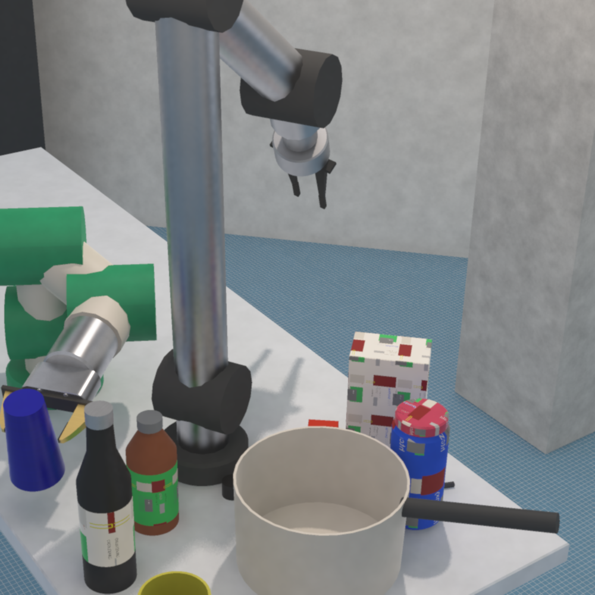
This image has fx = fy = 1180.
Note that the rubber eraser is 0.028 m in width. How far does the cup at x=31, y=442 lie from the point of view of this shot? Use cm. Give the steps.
Physical size ≈ 12.5 cm
Edges: (12, 392), (43, 490)
Size in the image = √((43 - 12)² + (490 - 392)²) = 103 px
Distance from the camera = focal length × physical size / size in the image = 1180 × 12.5 / 103 = 143.2 cm
